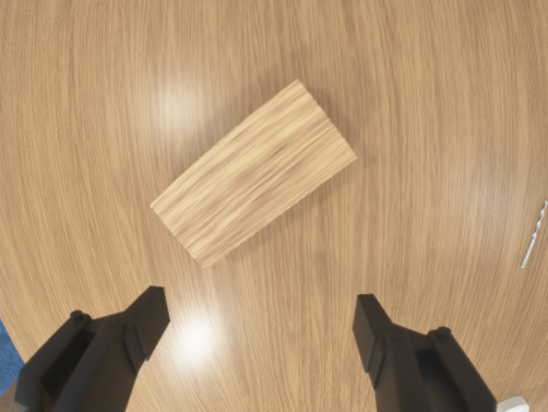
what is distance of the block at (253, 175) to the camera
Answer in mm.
165mm
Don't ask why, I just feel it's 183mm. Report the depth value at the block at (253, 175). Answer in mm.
165mm
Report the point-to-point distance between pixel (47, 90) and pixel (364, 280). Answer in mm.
310mm
